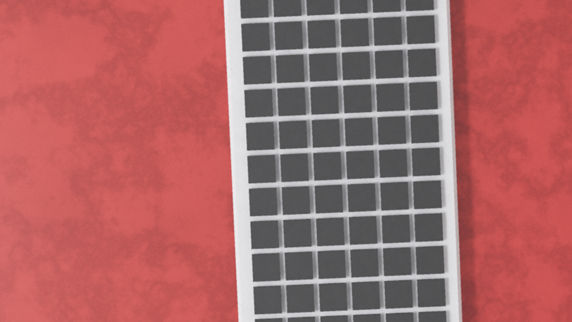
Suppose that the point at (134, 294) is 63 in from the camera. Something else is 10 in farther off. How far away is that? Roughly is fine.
Going by the figure you gave, it's 73 in.
